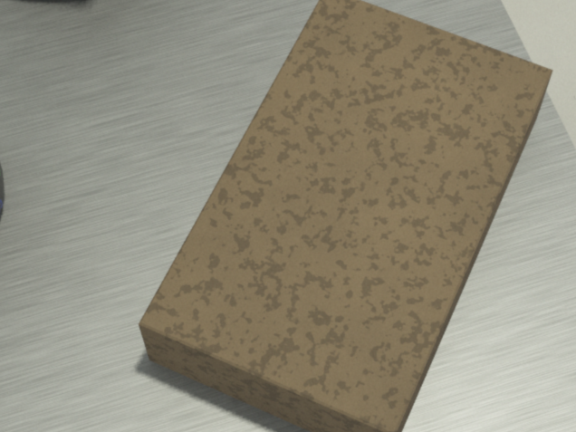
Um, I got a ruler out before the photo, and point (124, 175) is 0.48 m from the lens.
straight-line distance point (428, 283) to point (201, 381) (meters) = 0.09
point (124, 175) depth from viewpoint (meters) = 0.48
